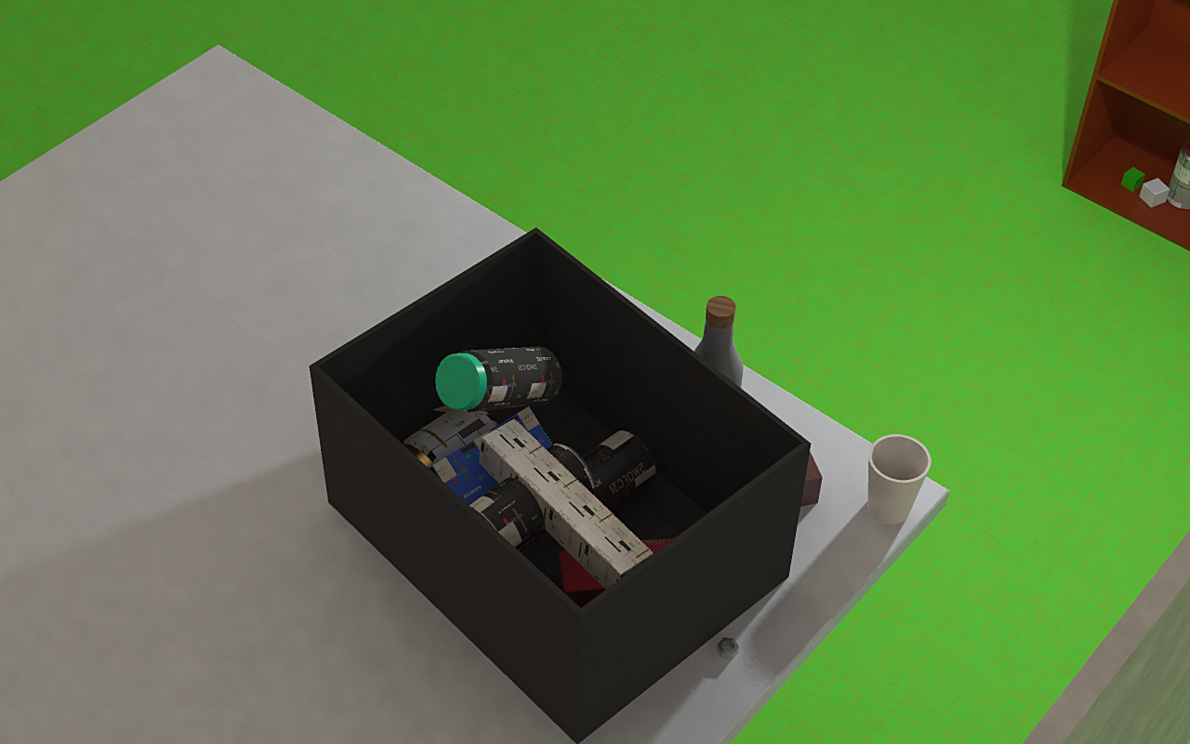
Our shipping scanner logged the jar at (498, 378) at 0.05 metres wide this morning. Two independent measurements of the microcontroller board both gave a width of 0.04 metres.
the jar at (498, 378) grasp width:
0.05 metres
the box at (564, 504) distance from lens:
1.52 metres
